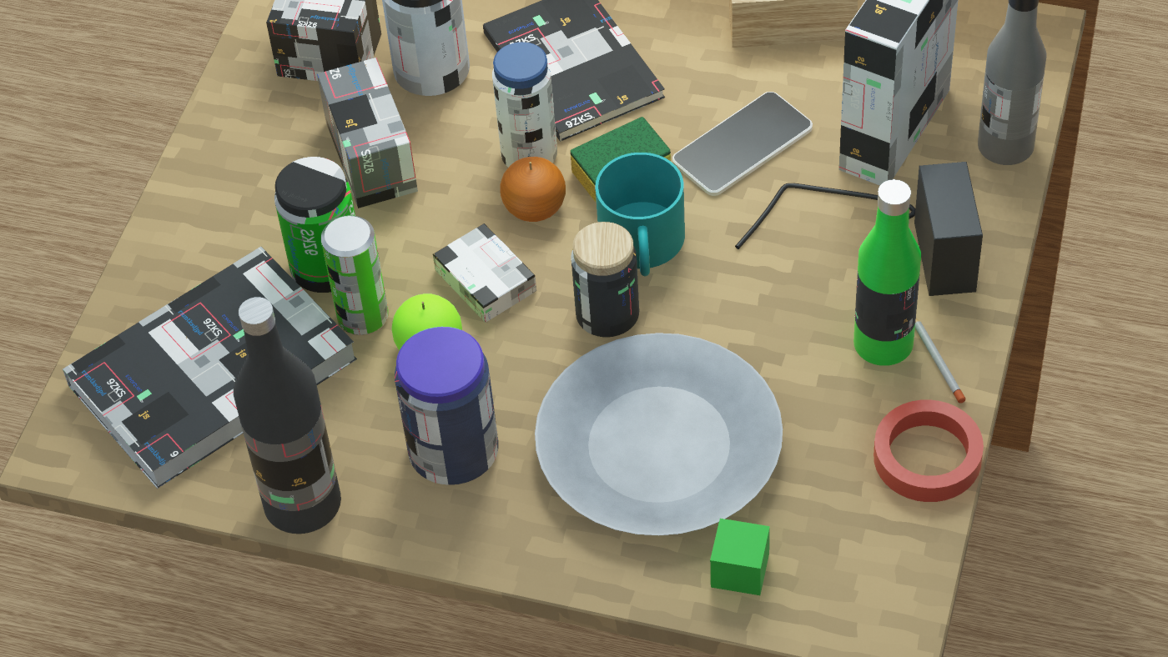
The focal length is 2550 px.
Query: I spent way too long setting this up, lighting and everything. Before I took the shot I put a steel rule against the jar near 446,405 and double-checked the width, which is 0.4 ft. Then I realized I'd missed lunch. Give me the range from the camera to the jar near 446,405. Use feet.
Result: around 10.9 ft
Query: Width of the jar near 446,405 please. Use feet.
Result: 0.4 ft
